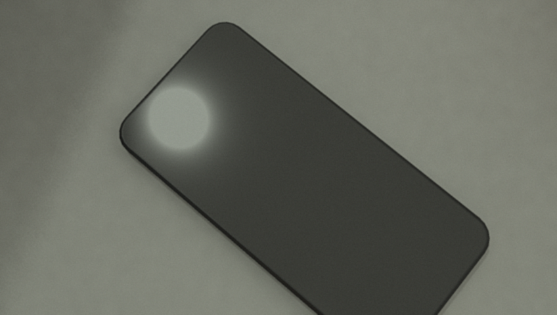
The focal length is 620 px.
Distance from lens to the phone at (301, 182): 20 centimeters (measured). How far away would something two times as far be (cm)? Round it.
It works out to 40 centimeters.
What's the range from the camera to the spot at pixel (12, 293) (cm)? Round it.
The depth is 20 centimeters.
